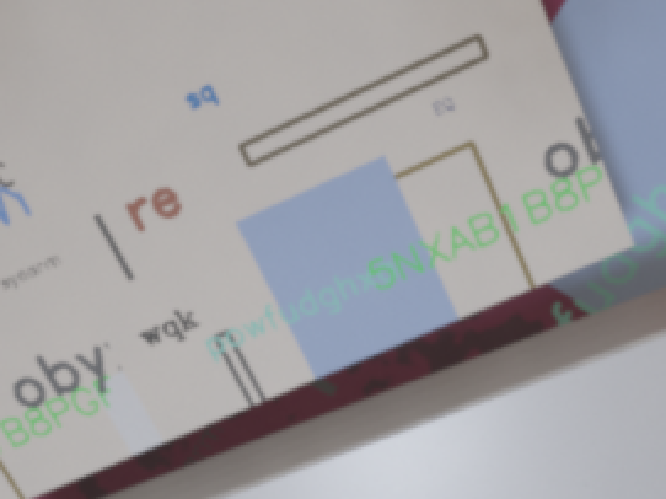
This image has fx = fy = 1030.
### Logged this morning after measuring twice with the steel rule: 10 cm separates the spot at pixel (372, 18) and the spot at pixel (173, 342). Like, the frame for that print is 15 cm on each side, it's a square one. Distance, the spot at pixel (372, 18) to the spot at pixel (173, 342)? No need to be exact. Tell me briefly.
I get 10 cm.

